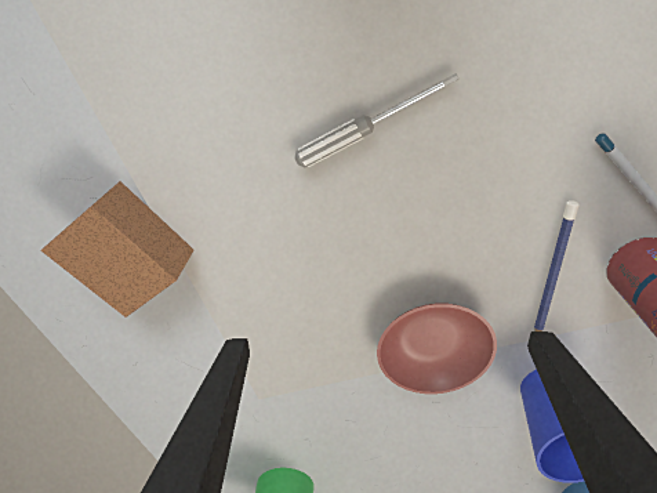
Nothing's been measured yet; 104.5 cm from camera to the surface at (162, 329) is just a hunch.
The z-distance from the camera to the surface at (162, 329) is 43.3 cm.
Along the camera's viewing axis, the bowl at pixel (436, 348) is 42.6 cm out.
